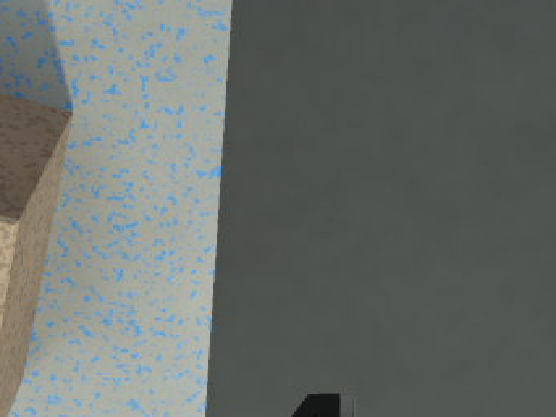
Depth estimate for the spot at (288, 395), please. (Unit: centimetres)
34.4
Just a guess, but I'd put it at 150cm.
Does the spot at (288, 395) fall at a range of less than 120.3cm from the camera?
yes
